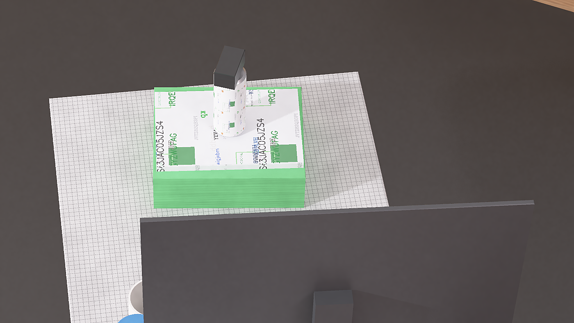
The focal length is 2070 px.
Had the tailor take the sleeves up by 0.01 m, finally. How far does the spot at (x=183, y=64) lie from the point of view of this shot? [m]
4.66 m
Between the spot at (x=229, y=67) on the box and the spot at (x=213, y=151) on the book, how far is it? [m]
0.17 m
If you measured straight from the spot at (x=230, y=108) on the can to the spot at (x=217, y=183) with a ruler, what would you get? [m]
0.13 m
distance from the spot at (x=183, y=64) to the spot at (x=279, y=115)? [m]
1.21 m
